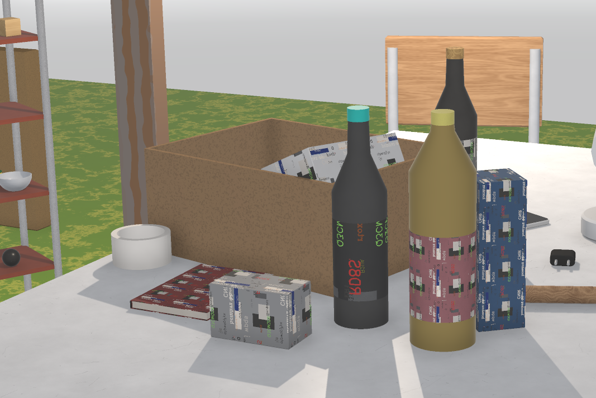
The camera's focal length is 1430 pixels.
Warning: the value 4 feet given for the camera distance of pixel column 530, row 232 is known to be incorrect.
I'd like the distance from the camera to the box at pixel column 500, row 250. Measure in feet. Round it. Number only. 6
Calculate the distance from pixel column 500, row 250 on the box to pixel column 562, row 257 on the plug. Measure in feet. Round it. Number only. 1
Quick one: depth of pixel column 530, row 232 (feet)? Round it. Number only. 8
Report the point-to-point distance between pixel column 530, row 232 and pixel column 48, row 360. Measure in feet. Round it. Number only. 3
